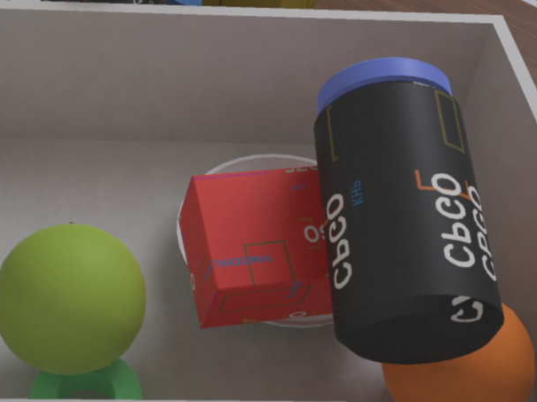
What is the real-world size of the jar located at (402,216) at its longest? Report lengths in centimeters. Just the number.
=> 15.4
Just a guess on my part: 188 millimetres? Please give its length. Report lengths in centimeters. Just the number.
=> 15.4
